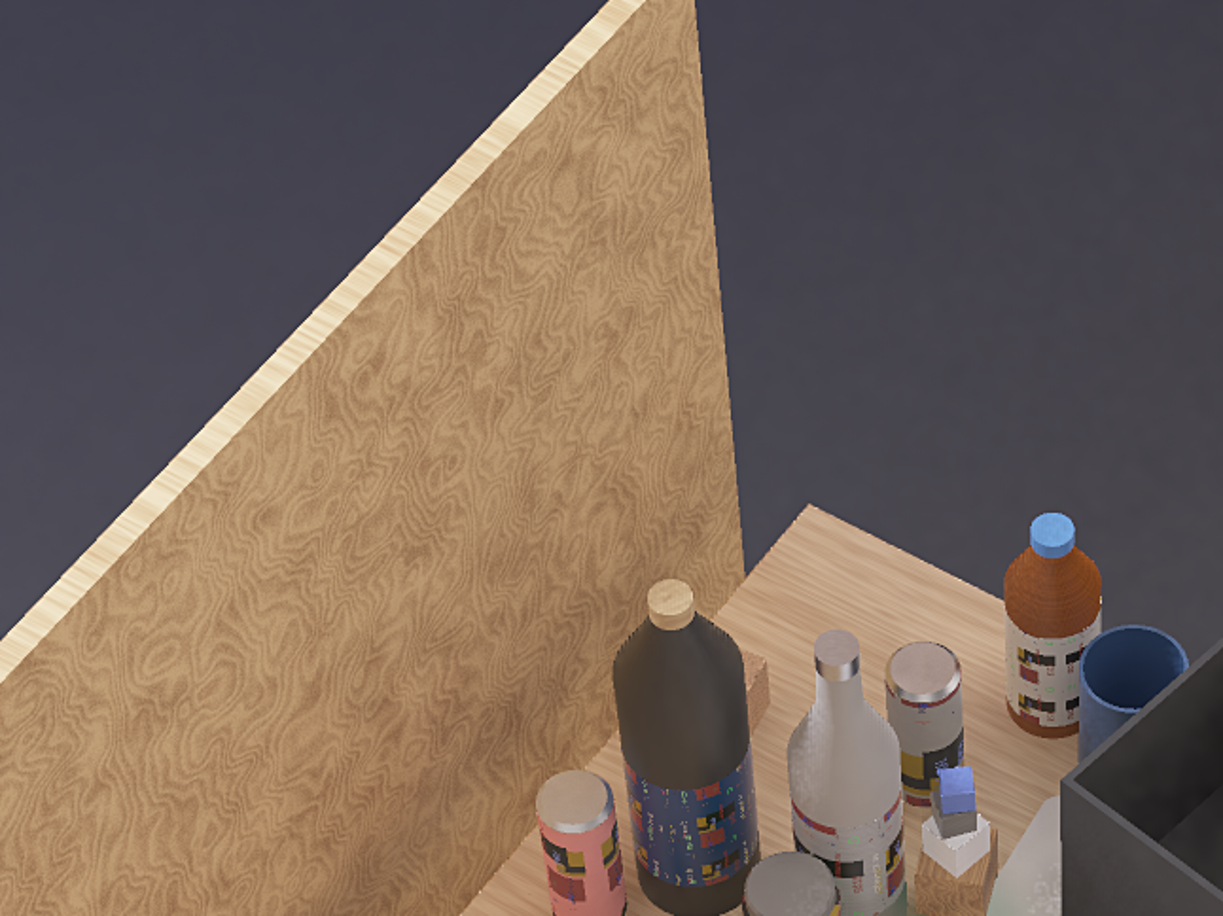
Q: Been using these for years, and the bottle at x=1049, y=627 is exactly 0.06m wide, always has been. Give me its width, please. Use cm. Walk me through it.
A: Actual size ≈ 6.0 cm (given)
Answer: 6.0 cm
